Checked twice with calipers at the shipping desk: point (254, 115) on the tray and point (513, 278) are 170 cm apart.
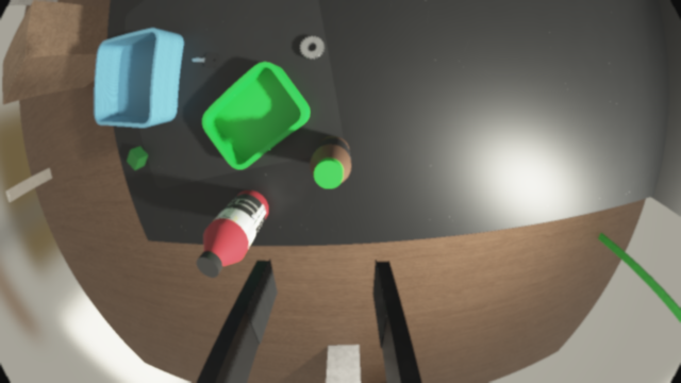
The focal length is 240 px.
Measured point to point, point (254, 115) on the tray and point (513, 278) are 170 cm apart.
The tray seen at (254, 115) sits 23.9 cm from the camera.
